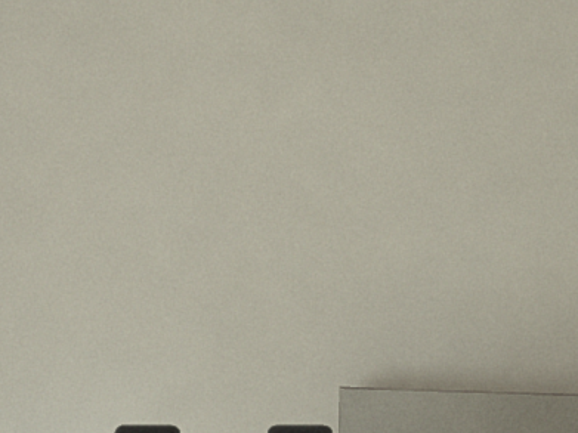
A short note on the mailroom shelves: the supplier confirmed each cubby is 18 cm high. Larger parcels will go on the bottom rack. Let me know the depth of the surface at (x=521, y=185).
25.7 cm
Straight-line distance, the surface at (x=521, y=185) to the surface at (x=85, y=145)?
17.3 cm
